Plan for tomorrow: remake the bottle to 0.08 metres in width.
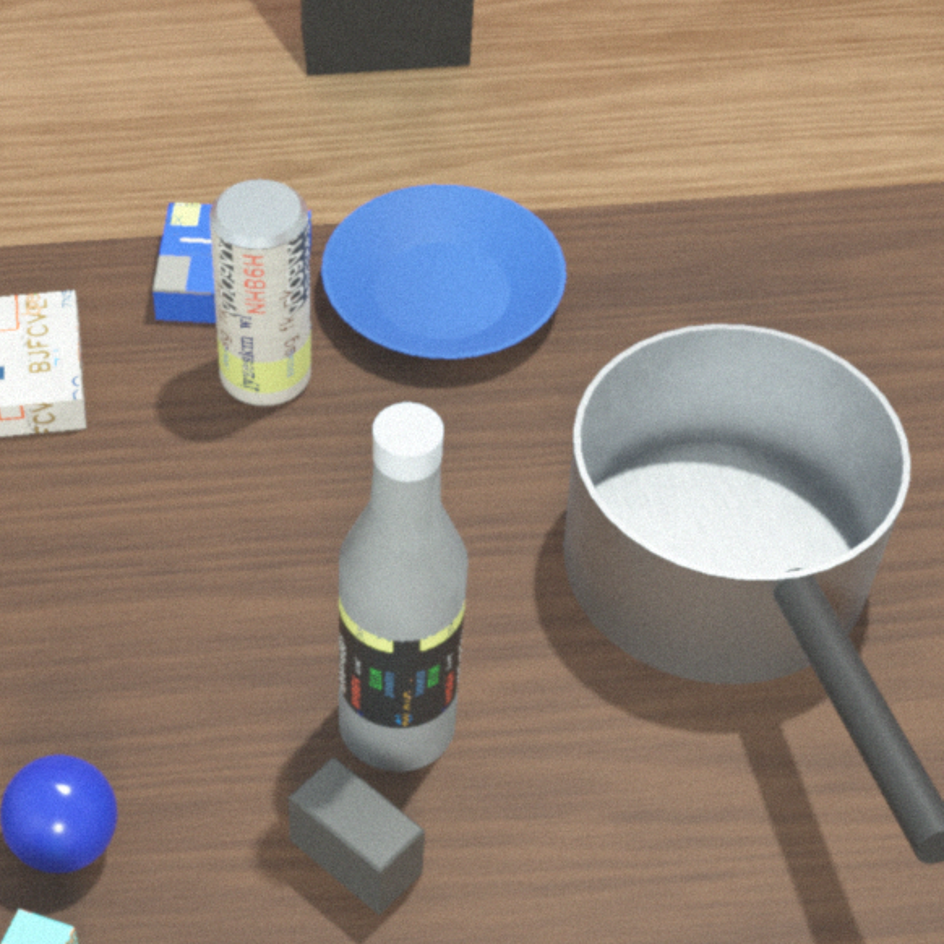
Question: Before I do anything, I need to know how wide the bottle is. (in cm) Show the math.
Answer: Distance ≈ 98.2 cm
Endpoints: (339, 587), (464, 587)
Span in the image = 464 − 339 = 125 px
Focal length ≈ 2130 px
Physical span = distance × span in the image ÷ focal length = 98.2 × 125 ÷ 2130 = 5.8 cm
